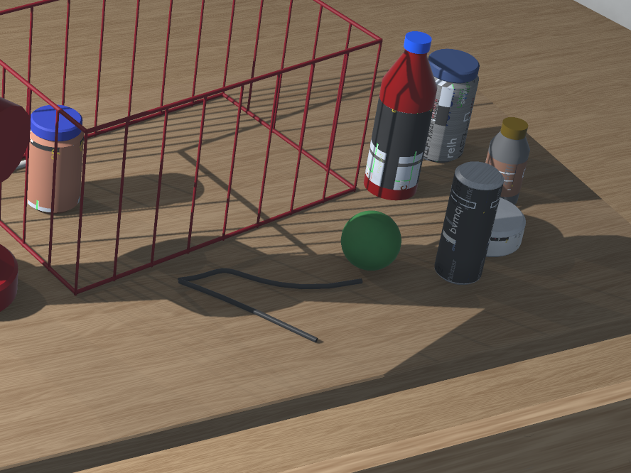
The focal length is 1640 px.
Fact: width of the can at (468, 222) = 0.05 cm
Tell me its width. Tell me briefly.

I think there's been a mix-up: it looks like 0.05 m, not 0.05 cm.

